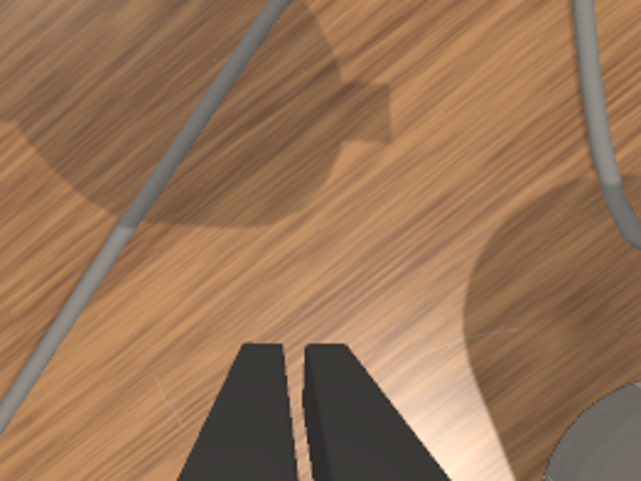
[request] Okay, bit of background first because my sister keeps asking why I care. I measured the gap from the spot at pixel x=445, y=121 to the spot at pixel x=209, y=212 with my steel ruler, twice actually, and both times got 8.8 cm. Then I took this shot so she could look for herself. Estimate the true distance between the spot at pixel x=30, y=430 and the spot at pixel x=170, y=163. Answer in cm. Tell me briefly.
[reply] It comes to 11.2 cm.
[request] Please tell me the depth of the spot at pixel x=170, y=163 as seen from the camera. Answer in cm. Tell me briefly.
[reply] 23 cm.
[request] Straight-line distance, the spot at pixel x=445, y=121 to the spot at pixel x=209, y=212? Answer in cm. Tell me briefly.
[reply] It comes to 8.8 cm.
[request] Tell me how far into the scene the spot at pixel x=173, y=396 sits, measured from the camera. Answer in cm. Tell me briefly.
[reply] The depth is 24.4 cm.
